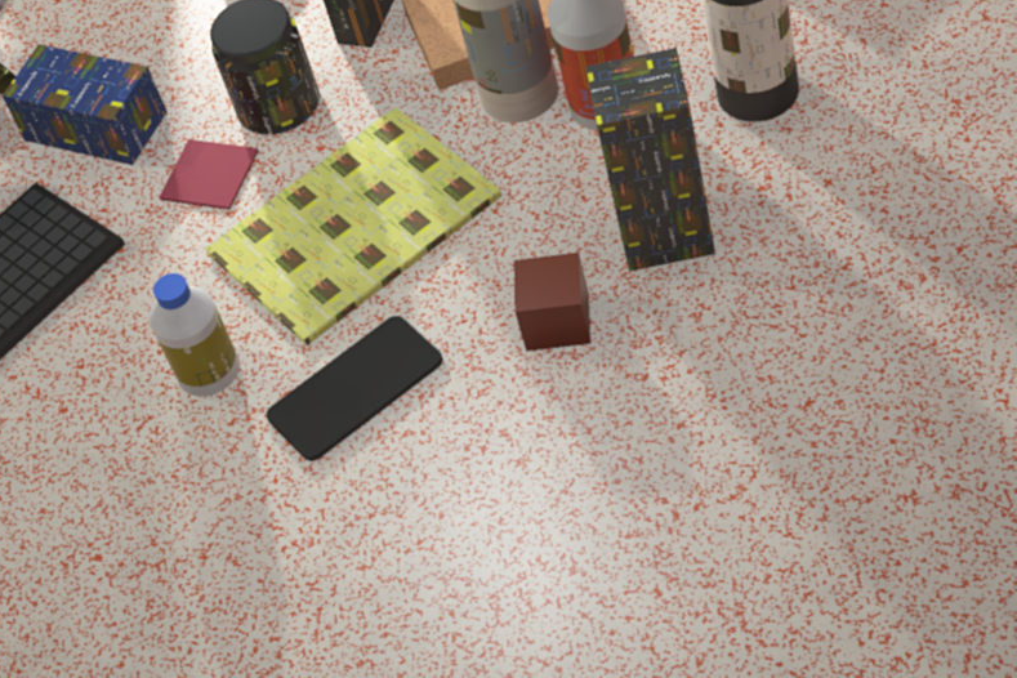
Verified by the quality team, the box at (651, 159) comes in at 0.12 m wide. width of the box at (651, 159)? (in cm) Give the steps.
Real size = 12.0 cm, as given
No estimate is needed, so the answer is 12.0 cm.
